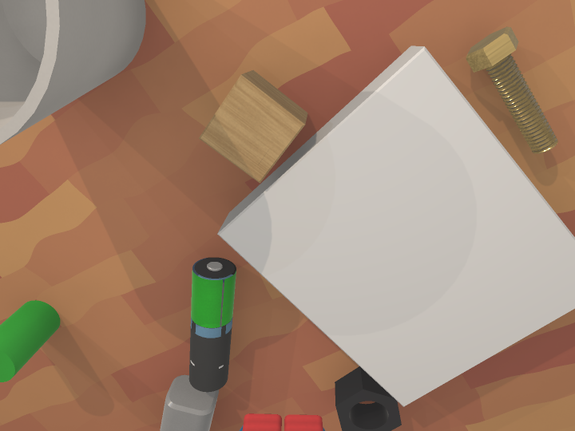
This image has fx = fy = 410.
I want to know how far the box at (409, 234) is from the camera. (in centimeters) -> 16.7 cm
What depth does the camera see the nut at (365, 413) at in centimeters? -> 23.1 cm
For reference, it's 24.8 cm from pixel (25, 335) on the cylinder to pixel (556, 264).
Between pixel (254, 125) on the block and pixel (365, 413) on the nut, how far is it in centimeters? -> 17.4 cm
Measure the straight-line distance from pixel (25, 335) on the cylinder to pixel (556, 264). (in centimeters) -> 24.8 cm
